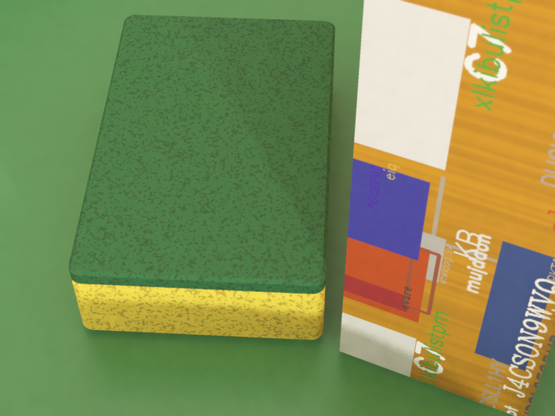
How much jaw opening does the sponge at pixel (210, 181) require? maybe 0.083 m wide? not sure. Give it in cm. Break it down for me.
Depth ≈ 32.7 cm
Endpoints: (90, 171), (329, 180)
Apparent size = sqrt((329 - 90)^2 + (180 - 171)^2) = 239 px
Focal length ≈ 1080 px
Actual size = depth * apparent size / focal length = 32.7 * 239 / 1080 = 7.2 cm
